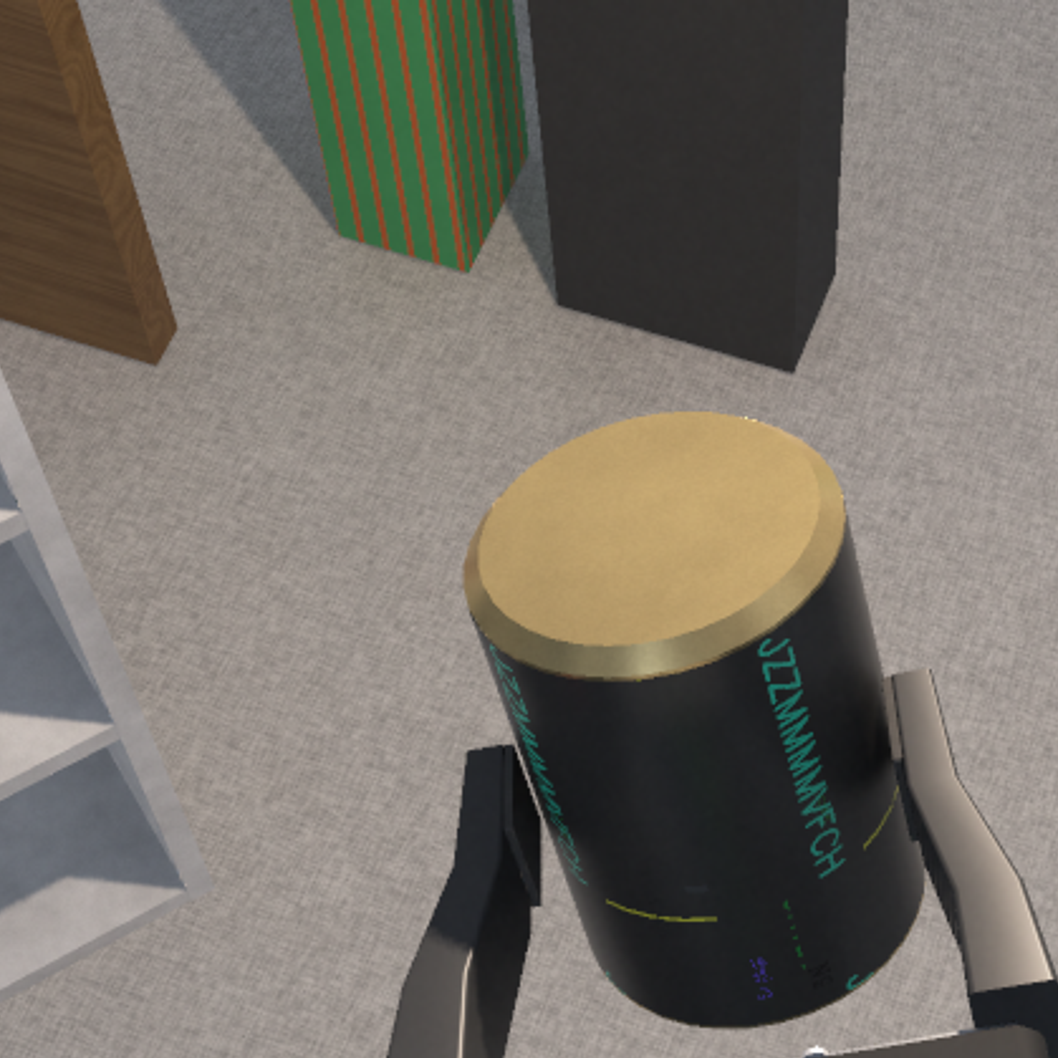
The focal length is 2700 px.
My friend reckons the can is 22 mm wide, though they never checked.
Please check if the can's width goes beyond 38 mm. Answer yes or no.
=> yes
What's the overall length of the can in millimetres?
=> roughly 126 mm
